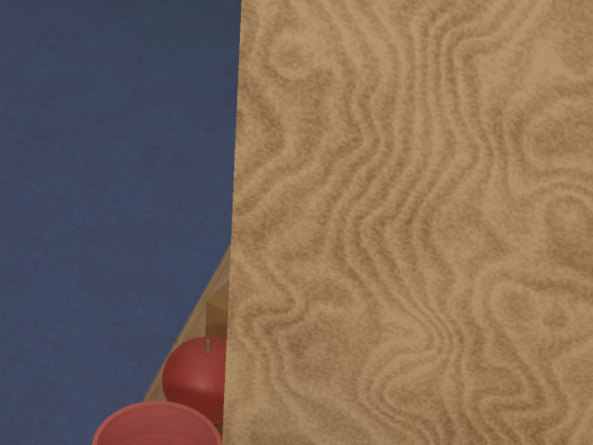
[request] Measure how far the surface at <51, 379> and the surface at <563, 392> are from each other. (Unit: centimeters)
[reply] 146.5 cm
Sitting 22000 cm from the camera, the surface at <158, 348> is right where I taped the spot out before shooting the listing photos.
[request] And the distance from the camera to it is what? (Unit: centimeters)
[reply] About 267.4 cm, going by the photo. Is 22000 cm a typo?
